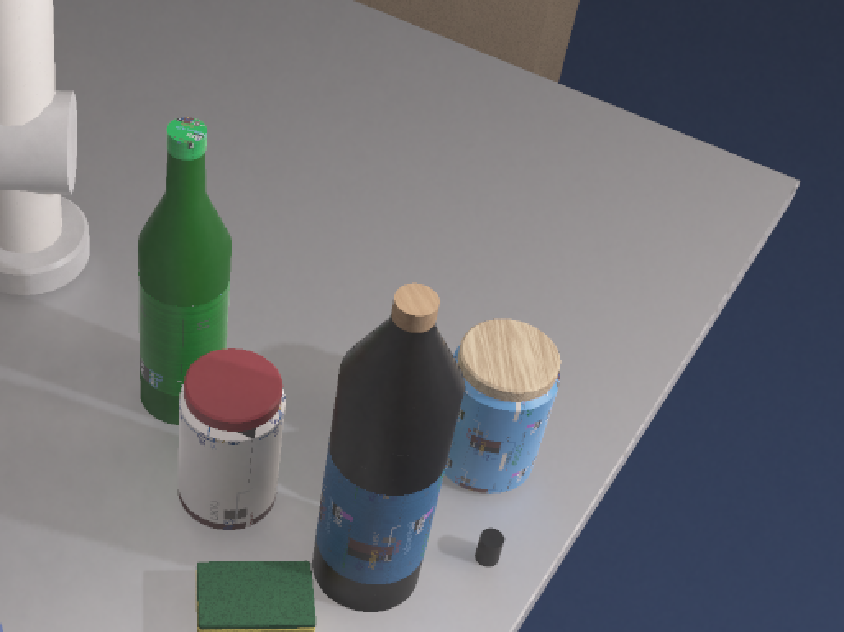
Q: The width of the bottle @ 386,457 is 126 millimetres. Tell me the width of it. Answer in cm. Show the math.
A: Physical size = 12.6 cm, as given
There's nothing to calculate: the width is 12.6 cm.
